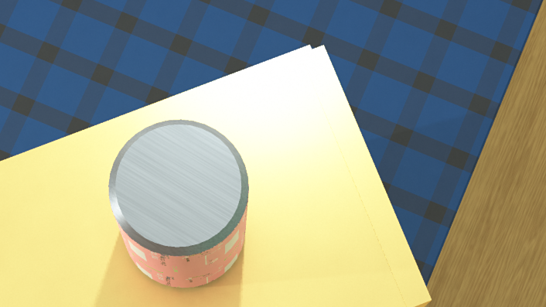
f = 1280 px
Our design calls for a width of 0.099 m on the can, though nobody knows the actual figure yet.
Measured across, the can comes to 0.072 m.
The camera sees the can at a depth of 0.666 m.
